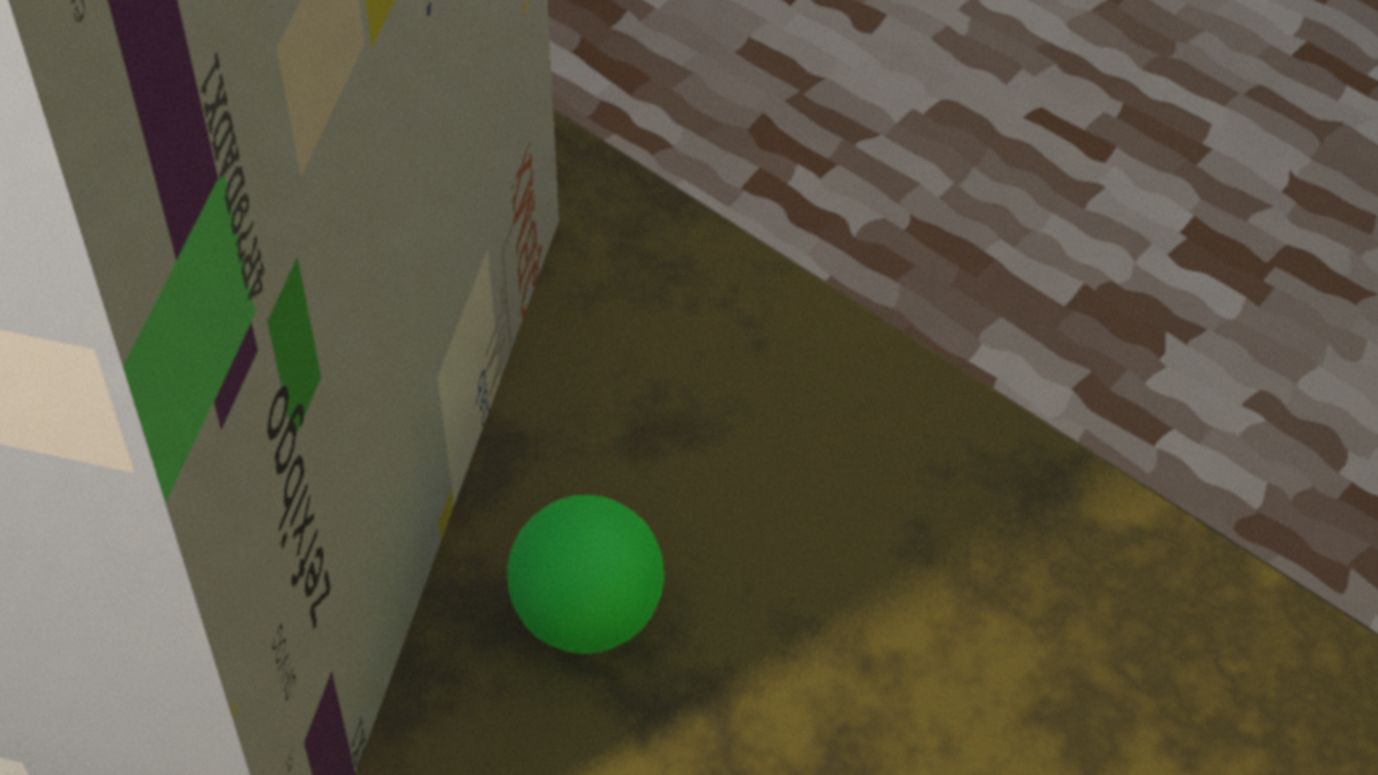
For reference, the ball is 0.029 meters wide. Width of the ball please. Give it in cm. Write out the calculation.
Actual span = 2.9 cm (from the question)
No estimate is needed, so the answer is 2.9 cm.
